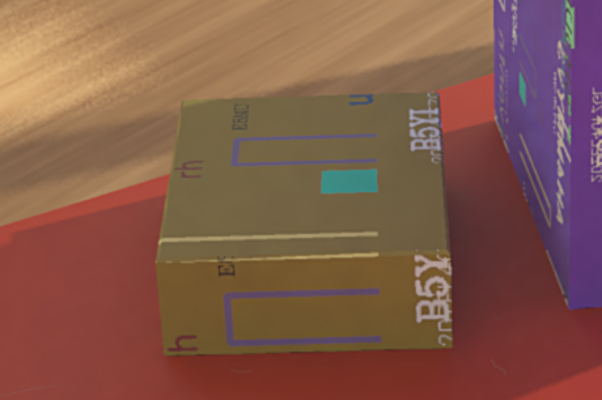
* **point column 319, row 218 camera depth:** 52.8 centimetres
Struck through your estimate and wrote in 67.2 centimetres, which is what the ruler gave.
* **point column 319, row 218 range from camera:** 67.2 centimetres
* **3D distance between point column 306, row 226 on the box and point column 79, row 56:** 23.7 centimetres
